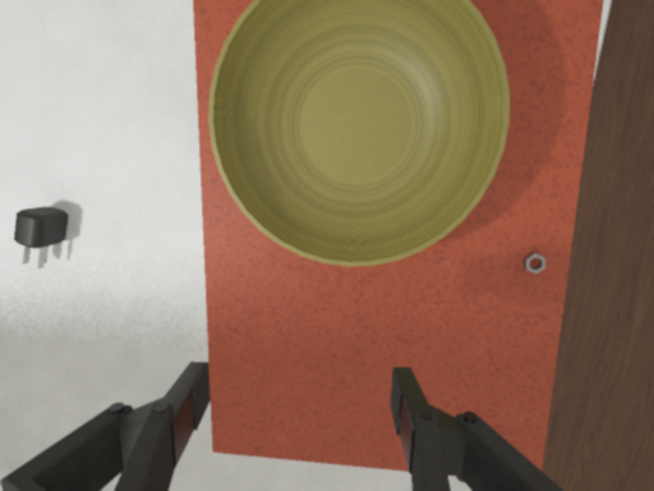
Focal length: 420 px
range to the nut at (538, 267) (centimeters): 30.1
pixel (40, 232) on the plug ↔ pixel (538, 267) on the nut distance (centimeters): 36.7
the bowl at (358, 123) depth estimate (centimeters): 29.7
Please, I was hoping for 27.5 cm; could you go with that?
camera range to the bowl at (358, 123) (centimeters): 29.7
